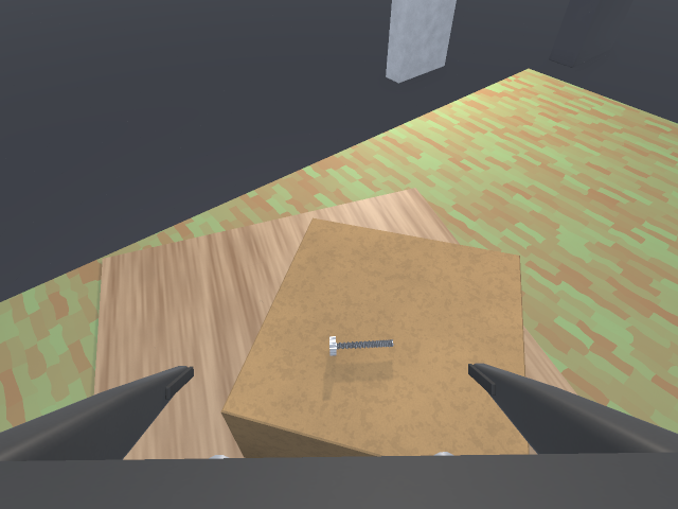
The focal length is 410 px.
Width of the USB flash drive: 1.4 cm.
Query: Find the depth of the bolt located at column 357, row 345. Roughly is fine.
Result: 21 cm.
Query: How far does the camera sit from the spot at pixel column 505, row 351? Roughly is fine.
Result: 21 cm.
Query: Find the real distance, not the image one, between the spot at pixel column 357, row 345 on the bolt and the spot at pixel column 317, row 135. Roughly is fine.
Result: 155 cm.
